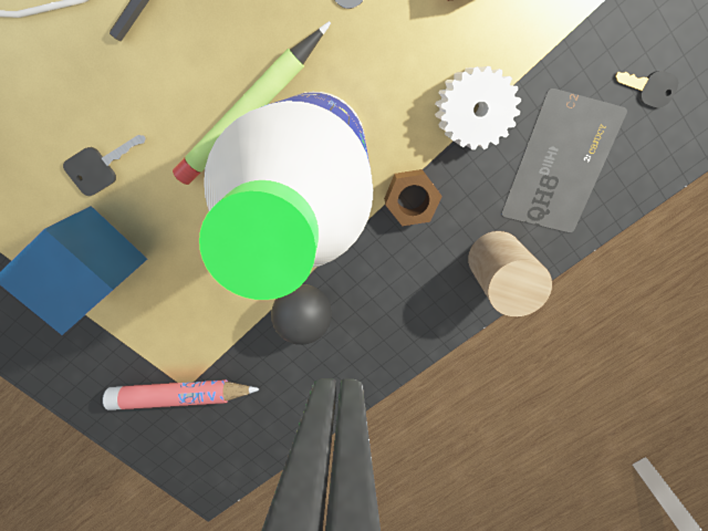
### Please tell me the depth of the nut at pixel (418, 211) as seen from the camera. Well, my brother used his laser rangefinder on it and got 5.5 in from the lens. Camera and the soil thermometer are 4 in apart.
5.5 in.

